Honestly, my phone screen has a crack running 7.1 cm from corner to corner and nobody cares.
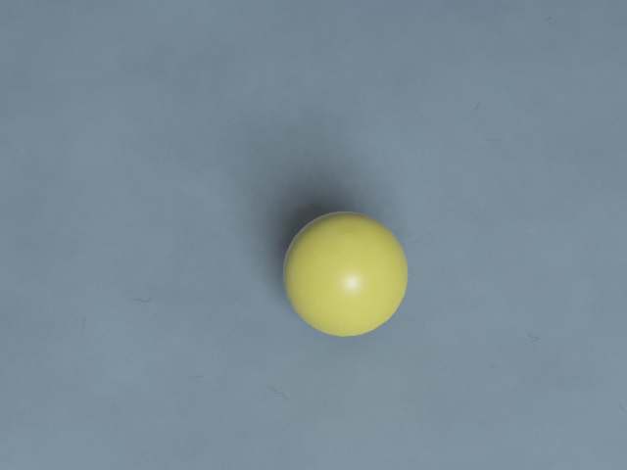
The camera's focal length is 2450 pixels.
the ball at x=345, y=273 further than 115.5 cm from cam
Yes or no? No.
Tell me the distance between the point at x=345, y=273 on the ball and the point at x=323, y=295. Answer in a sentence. Measured in 3D, the distance from the point at x=345, y=273 on the ball to the point at x=323, y=295 is 1 cm.
